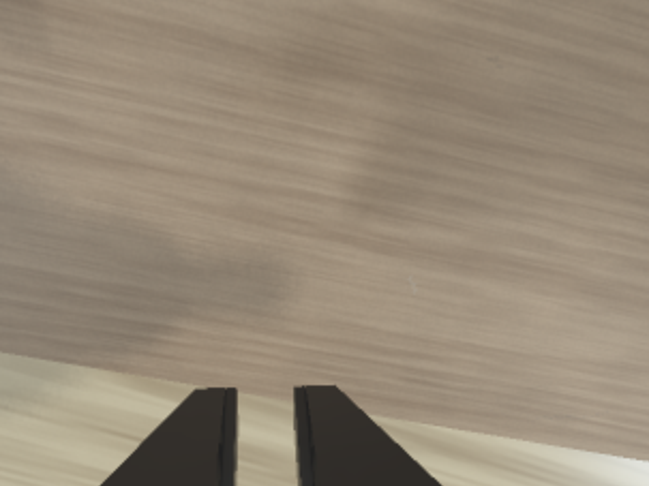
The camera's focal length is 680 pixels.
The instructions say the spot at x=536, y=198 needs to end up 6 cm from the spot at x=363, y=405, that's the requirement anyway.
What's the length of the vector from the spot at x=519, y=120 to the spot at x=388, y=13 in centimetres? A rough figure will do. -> 3 cm
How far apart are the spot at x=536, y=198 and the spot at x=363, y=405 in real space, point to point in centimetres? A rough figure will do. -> 7 cm
